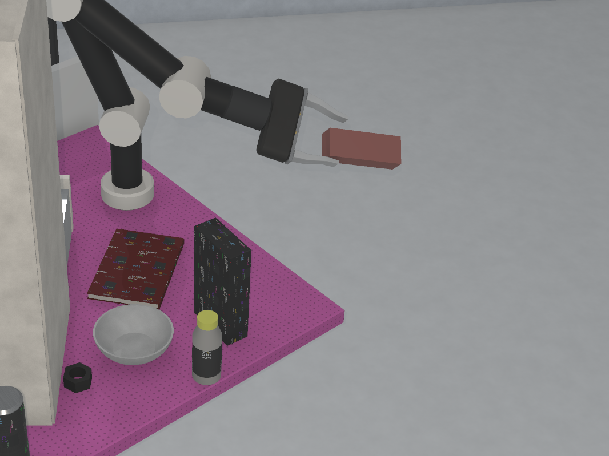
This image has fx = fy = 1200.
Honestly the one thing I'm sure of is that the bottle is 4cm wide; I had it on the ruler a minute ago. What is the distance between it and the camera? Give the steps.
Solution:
Physical span = 4.0 cm, as given
Edges: (192, 347), (221, 347)
Span in pixels = 221 - 192 = 29 px
Distance from the camera = focal length · physical span / span in pixels = 1200 · 4.0 / 29 = 165.5 cm
